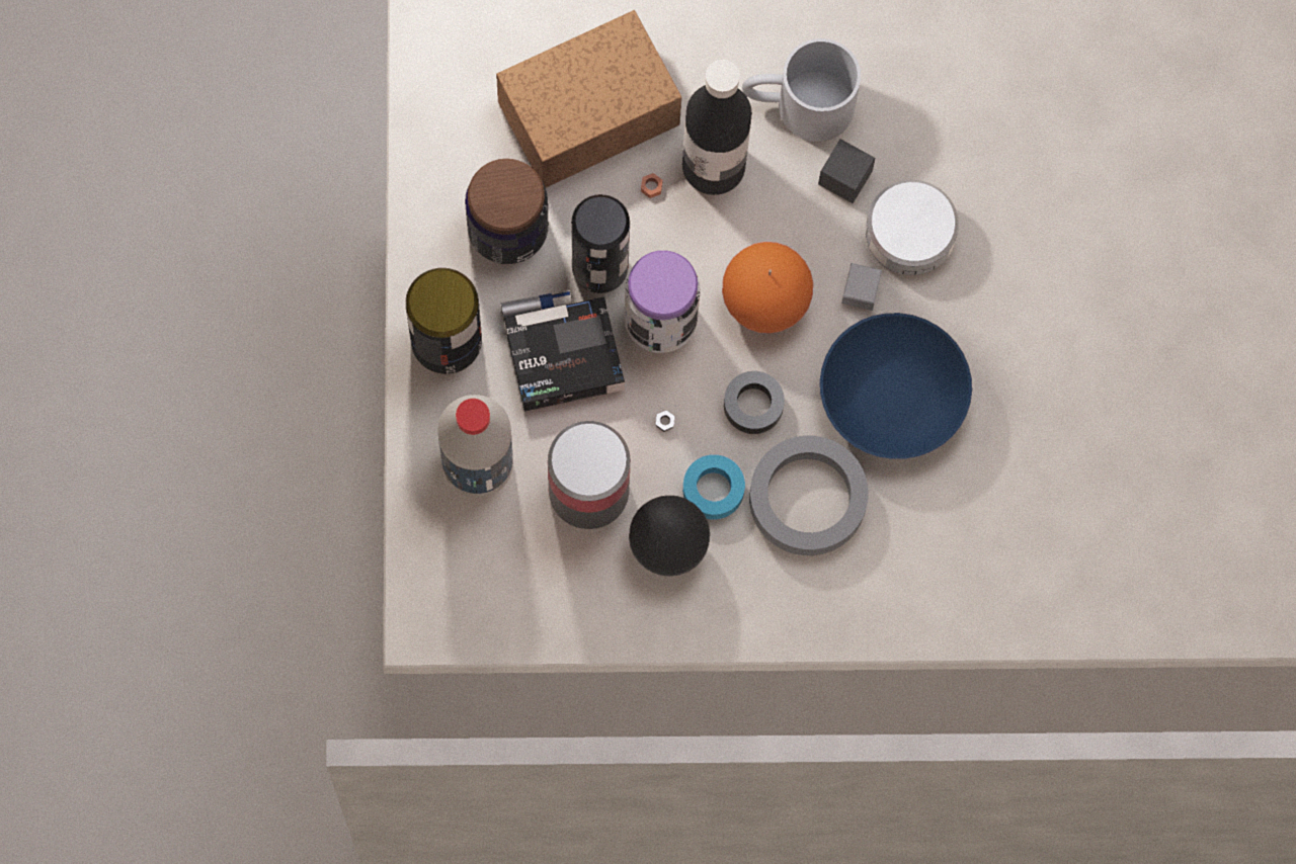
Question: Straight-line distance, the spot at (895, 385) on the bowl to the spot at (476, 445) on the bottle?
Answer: about 0.42 m

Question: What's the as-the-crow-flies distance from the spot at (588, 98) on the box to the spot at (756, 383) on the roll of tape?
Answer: about 0.31 m

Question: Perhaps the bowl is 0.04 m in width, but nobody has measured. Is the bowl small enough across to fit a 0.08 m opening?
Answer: no

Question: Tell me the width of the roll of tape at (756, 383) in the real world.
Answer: about 0.05 m

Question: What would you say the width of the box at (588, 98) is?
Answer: about 0.15 m

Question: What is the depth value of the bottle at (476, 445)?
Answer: about 3.31 m

